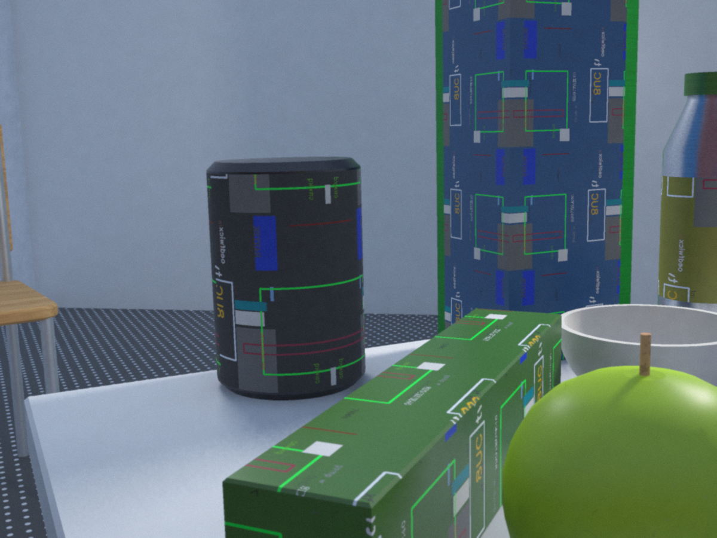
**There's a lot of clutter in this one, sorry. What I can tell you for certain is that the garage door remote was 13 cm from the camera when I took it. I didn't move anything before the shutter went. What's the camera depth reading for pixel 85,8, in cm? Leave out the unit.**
381.3

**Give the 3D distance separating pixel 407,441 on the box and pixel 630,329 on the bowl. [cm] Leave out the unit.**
23.3

